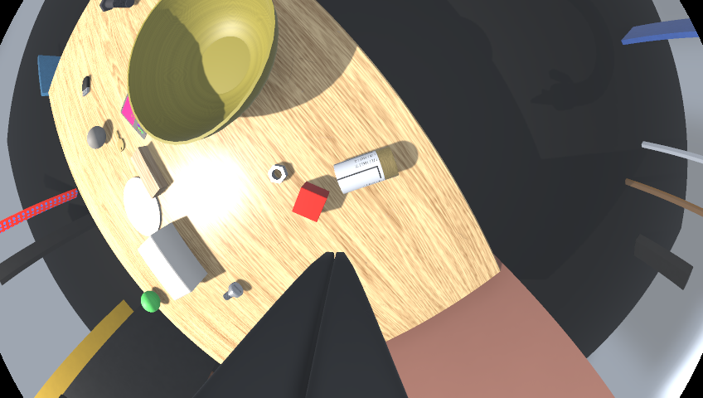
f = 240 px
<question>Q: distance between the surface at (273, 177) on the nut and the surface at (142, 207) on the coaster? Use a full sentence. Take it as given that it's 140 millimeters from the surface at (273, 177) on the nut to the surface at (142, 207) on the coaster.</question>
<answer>The straight-line distance between the surface at (273, 177) on the nut and the surface at (142, 207) on the coaster is 140 millimeters.</answer>
